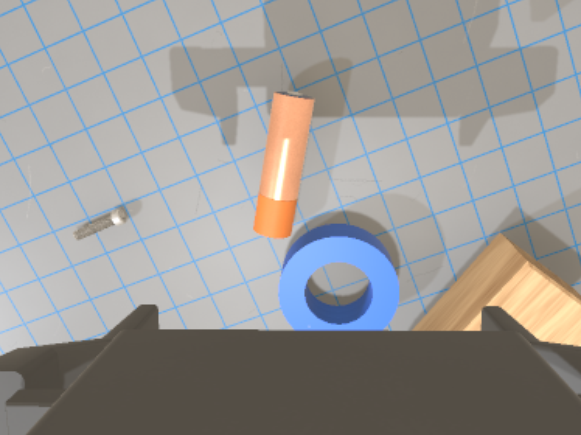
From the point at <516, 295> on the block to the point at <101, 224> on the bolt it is 193mm.
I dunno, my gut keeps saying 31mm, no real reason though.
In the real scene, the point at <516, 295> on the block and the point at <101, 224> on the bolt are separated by 193mm, point to point.
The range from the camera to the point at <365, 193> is 247mm.
